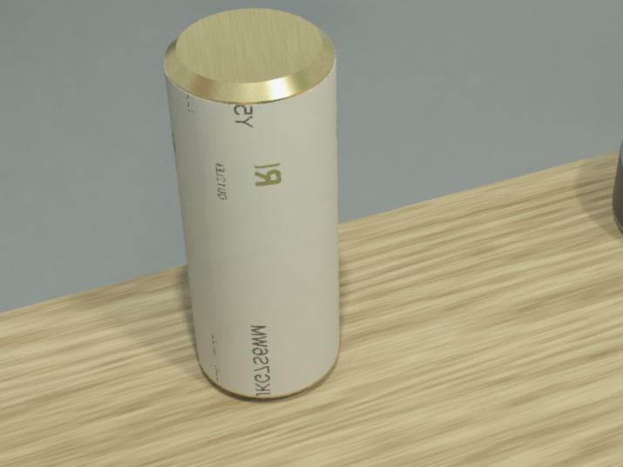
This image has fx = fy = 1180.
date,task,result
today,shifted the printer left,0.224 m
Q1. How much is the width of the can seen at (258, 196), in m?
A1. About 0.051 m

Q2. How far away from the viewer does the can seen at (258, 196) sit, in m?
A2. About 0.366 m

